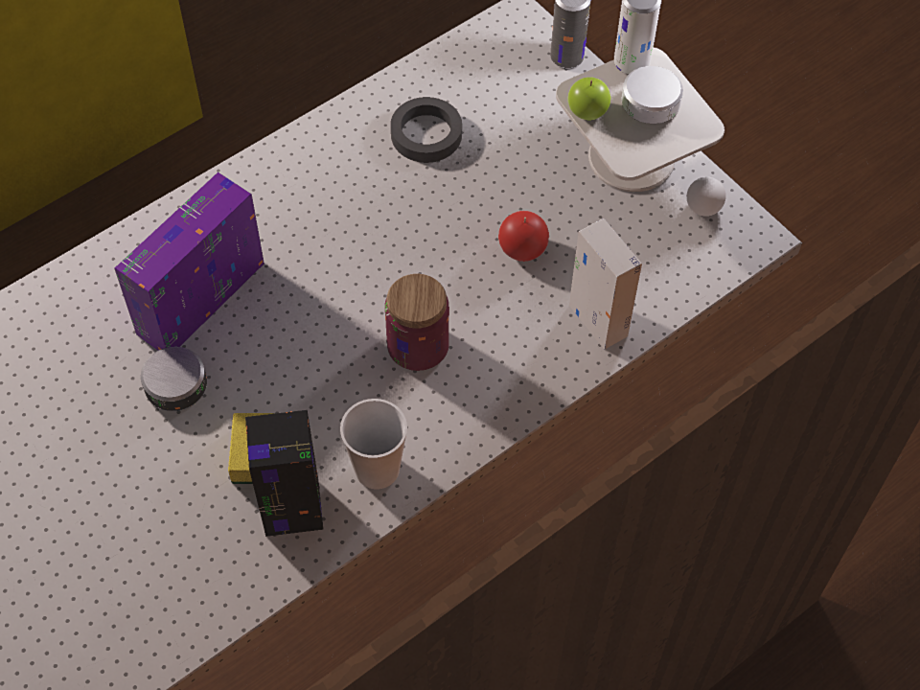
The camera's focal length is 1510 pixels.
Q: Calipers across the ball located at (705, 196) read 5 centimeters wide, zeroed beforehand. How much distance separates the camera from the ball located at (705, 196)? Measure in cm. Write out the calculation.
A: Physical size = 5.0 cm, as given
Endpoints: (692, 210), (720, 182)
Size in pixels = sqrt((720 - 692)^2 + (210 - 182)^2) = 40 px
Distance = focal length * physical size / size in pixels = 1510 * 5.0 / 40 = 188.8 cm
